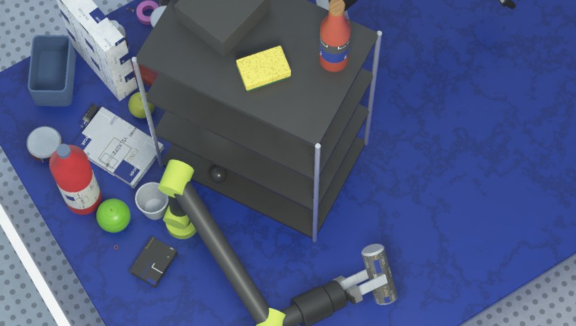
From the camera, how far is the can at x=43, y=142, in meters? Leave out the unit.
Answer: 3.35
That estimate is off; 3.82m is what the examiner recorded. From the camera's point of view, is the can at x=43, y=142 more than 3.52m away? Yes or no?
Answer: Yes.
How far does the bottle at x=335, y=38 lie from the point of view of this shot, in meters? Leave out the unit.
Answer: 3.03
